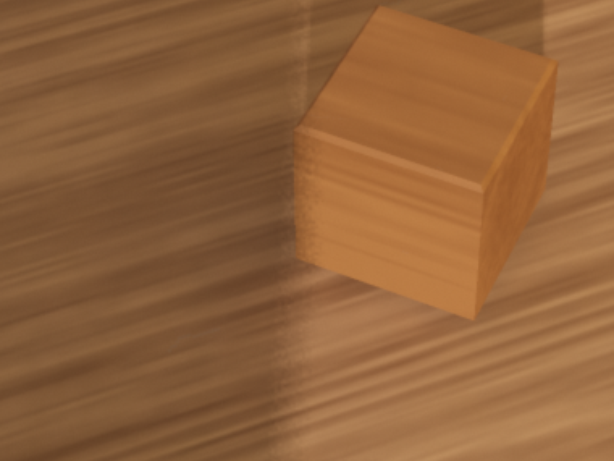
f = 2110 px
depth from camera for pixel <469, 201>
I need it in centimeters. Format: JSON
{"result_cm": 42.7}

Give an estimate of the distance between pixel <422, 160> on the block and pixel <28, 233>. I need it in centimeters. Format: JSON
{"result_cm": 9.8}

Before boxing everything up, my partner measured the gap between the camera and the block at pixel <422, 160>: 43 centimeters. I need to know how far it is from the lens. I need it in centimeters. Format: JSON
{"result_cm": 43}

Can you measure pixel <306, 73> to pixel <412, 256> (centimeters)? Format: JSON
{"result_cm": 7.7}

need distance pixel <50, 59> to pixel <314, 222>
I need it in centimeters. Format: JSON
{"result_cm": 9.4}

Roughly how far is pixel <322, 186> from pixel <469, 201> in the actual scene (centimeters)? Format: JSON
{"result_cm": 3.5}

